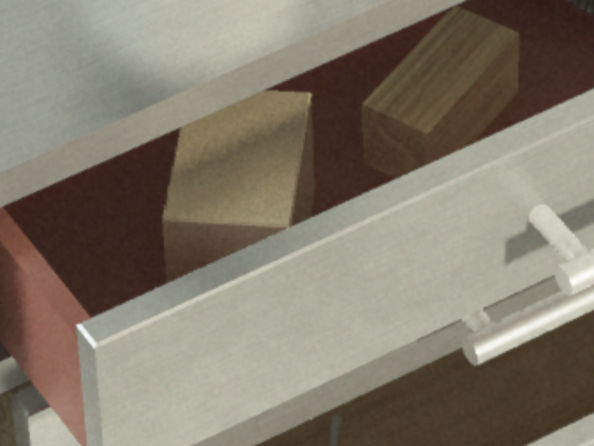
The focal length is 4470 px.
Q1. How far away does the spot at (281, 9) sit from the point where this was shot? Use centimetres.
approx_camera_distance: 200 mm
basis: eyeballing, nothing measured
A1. 149 cm

